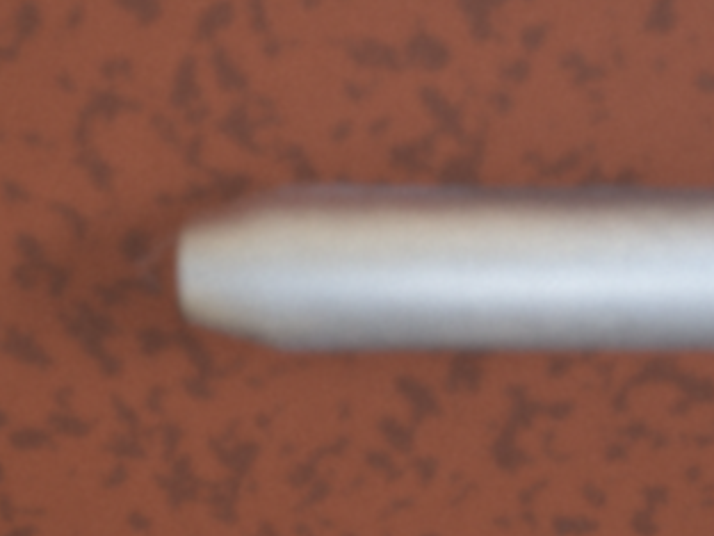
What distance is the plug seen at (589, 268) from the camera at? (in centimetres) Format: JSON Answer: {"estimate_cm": 7}
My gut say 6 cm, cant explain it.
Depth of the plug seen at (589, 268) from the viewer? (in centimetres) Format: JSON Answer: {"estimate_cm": 7}
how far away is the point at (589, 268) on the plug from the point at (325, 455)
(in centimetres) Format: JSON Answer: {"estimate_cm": 3.2}
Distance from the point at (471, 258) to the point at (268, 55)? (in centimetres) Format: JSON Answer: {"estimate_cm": 2.2}
